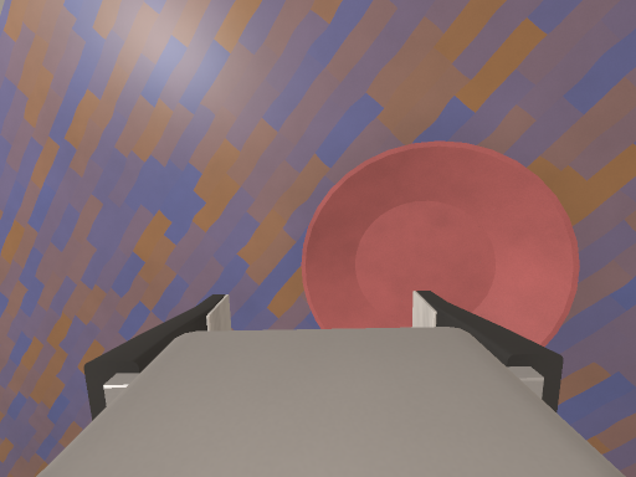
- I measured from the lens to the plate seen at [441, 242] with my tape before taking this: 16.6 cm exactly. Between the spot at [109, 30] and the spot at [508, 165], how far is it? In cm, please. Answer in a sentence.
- A string stretched from the spot at [508, 165] to the spot at [109, 30] would measure 26.1 centimetres.
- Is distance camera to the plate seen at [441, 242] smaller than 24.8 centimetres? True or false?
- true
